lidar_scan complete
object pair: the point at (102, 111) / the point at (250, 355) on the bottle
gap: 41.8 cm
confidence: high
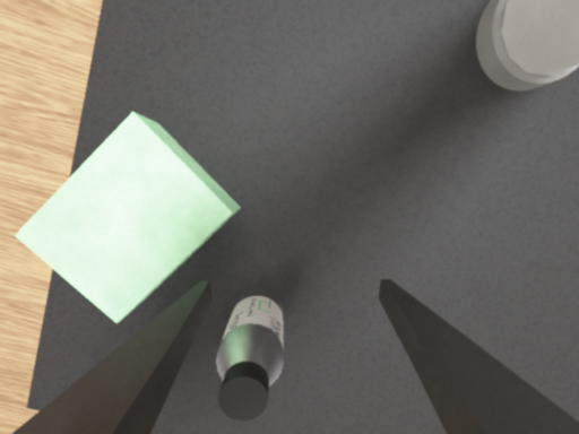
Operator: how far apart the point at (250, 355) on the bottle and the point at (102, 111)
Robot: 41.8 cm.
